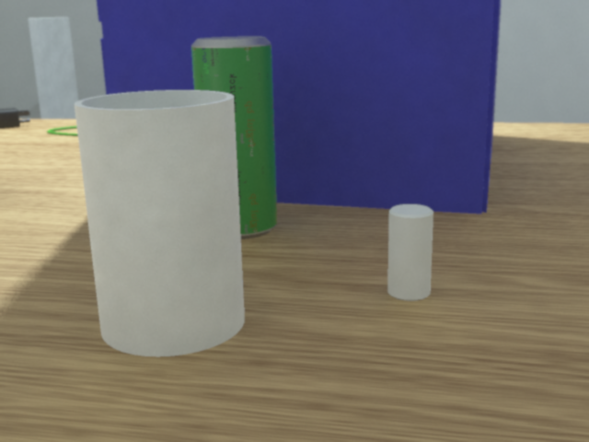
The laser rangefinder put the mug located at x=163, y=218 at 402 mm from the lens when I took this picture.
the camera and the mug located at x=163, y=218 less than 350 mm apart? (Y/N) N
